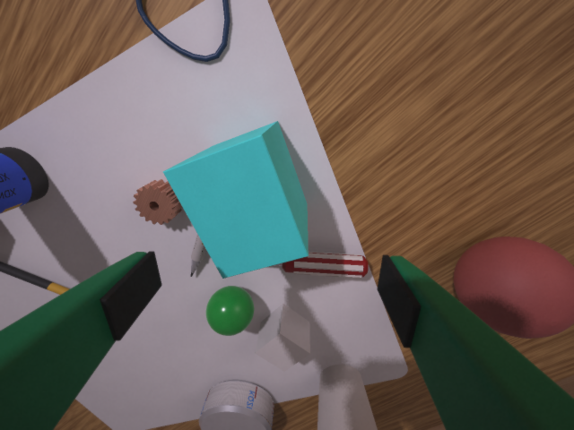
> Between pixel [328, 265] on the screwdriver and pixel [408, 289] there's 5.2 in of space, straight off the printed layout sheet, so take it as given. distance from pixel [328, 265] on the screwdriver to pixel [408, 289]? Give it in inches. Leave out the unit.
5.2
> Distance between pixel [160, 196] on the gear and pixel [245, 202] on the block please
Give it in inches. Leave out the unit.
4.2
